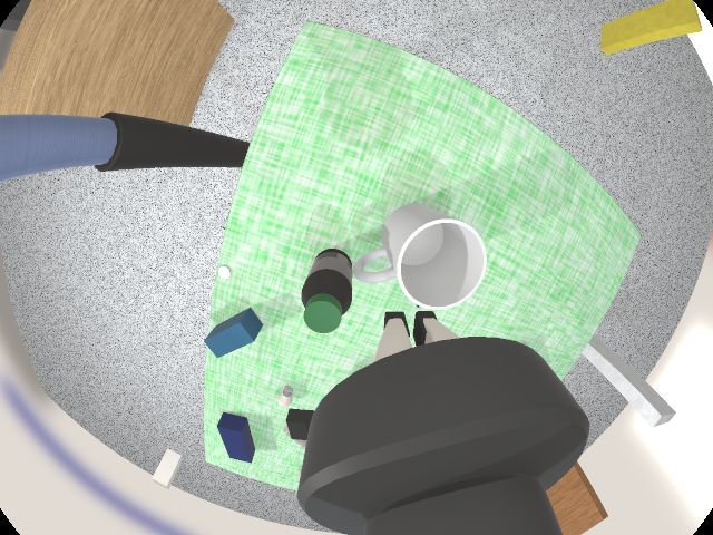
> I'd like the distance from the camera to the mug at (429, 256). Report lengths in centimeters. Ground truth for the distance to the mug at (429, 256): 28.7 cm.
28.7 centimetres
